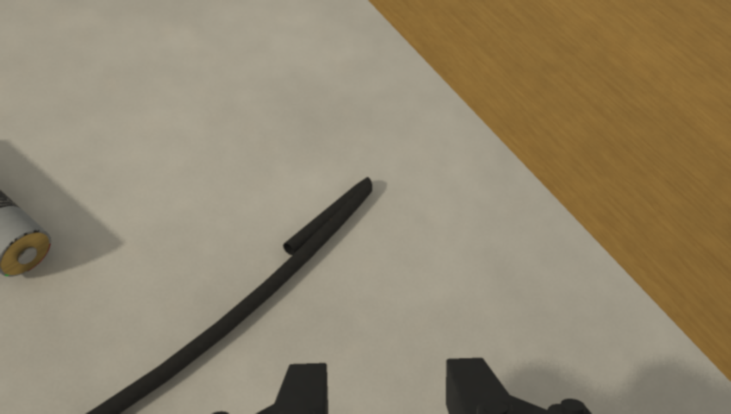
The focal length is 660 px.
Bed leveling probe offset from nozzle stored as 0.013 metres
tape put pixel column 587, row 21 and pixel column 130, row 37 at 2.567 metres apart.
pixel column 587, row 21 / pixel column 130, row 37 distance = 2.567 metres.
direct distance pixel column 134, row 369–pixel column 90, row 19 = 0.224 metres.
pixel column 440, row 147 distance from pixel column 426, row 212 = 0.051 metres.
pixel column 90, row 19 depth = 0.381 metres.
